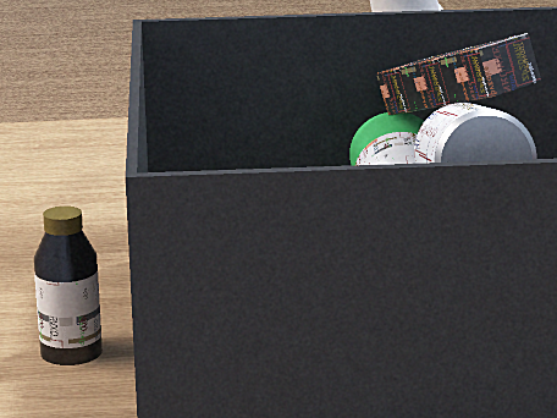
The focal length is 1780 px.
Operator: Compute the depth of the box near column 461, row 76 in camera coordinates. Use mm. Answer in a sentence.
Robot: The camera is separated from the box near column 461, row 76 by 1361 millimeters.
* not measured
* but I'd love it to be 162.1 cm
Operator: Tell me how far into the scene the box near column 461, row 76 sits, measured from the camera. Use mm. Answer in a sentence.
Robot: The range from the camera to the box near column 461, row 76 is 1361 millimeters.
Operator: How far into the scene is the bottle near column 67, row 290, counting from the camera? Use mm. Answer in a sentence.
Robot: The camera is separated from the bottle near column 67, row 290 by 1369 millimeters.
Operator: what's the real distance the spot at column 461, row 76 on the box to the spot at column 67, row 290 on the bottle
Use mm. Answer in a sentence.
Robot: Measured in 3D, the distance from the spot at column 461, row 76 on the box to the spot at column 67, row 290 on the bottle is 344 millimeters.
